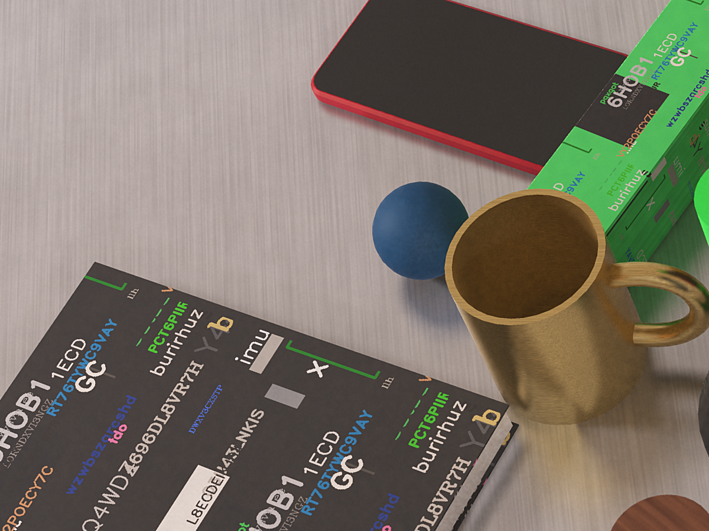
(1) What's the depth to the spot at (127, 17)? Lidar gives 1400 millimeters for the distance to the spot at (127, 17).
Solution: 1400 millimeters
